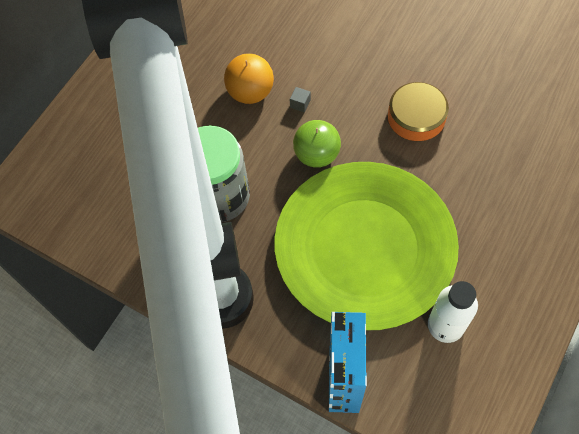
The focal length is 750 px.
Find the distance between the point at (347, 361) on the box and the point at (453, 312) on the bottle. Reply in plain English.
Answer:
Looks like 15.7 centimeters.
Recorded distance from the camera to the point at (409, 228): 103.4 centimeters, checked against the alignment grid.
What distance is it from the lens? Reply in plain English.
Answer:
Based on your figure, 103.4 centimeters.
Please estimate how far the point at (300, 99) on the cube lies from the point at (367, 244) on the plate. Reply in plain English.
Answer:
I get 24.2 centimeters.
